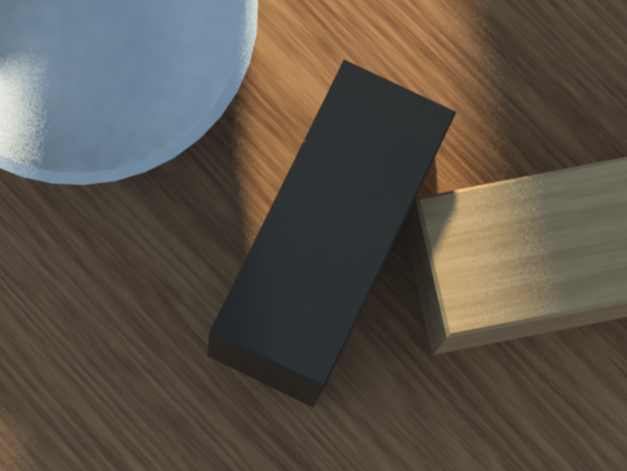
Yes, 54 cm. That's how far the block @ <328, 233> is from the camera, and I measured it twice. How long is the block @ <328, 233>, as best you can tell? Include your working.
Distance = 54.0 cm (from the question)
Opposite edges: (257, 380), (400, 85)
Span in the image = √((400 − 257)² + (380 − 85)²) = 328 px
Focal length ≈ 1910 px
Physical span = distance × span in the image / focal length = 54.0 × 328 / 1910 = 9.3 cm
